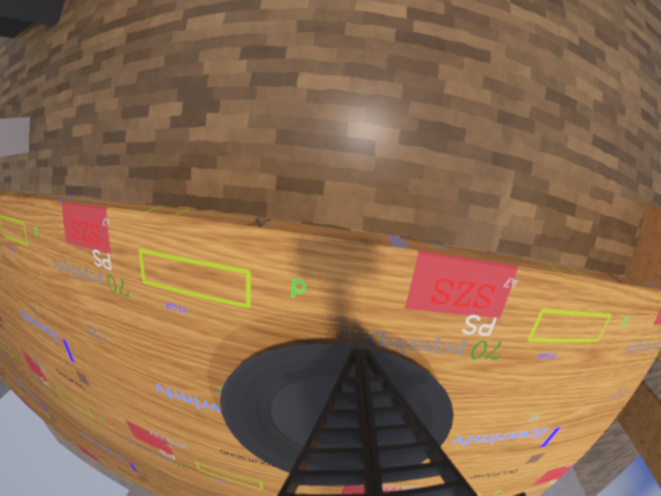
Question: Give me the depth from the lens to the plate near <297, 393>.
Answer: 0.25 meters

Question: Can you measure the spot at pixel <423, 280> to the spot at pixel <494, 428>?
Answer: 0.229 meters

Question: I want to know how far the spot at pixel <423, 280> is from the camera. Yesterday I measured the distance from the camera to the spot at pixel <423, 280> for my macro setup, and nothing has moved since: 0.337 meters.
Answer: 0.337 meters

